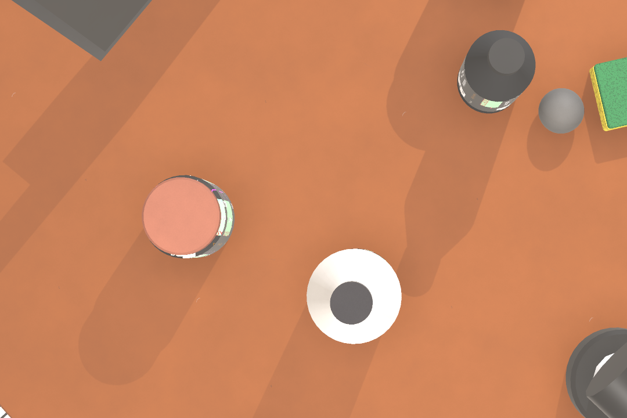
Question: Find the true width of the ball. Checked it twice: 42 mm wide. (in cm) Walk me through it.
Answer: Actual size = 4.2 cm (your figure)
Answer: 4.2 cm
